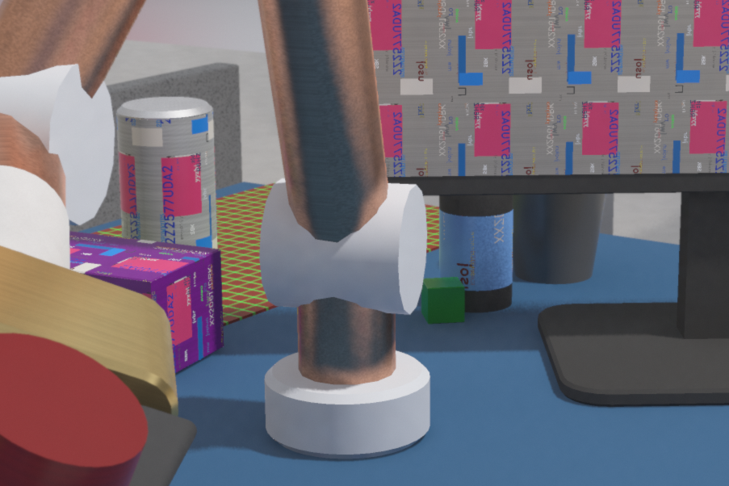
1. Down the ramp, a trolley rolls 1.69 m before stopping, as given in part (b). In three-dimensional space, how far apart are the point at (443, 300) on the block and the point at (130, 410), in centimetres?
Approximately 62.8 centimetres.
